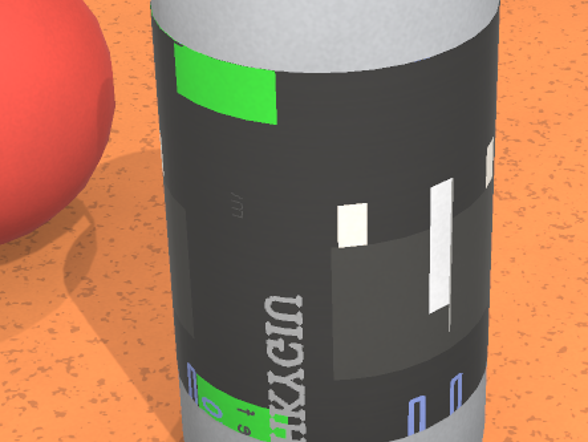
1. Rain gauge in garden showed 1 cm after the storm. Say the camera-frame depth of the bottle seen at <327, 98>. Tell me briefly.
23.1 cm.
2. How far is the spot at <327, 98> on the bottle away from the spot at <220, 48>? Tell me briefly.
Just about 1.6 cm.
